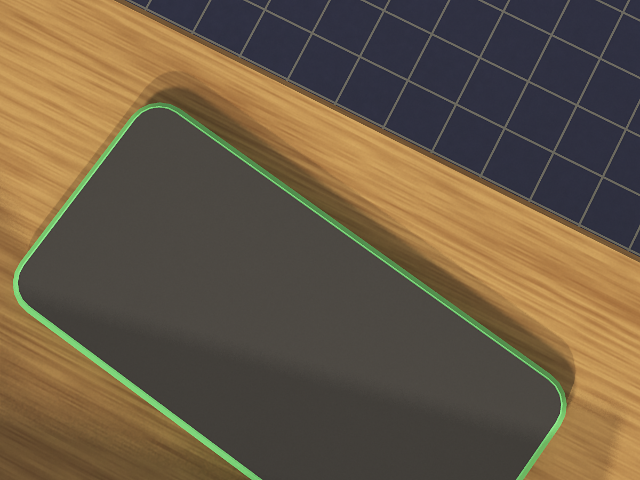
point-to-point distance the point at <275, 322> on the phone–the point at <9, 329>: 8.1 cm.
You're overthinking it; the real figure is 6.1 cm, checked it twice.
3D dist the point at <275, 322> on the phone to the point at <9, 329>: 6.1 cm.
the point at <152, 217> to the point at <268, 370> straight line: 4.3 cm.
